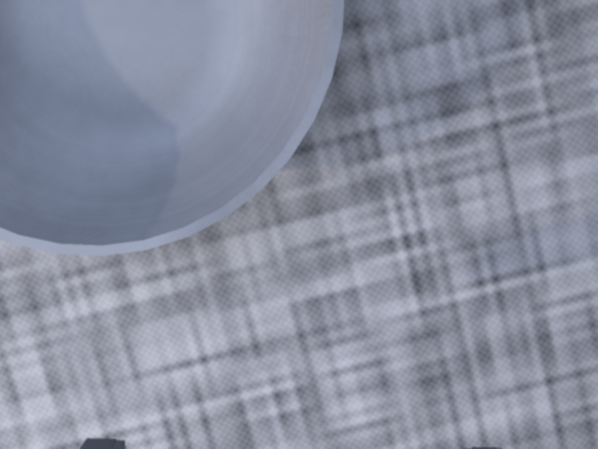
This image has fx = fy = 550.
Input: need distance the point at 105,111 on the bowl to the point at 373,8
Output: 97 mm
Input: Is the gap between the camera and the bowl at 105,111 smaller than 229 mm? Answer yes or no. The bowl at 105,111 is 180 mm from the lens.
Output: yes
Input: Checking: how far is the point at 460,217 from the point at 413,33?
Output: 64 mm
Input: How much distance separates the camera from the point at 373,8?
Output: 182 mm
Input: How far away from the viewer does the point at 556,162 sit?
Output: 189 mm
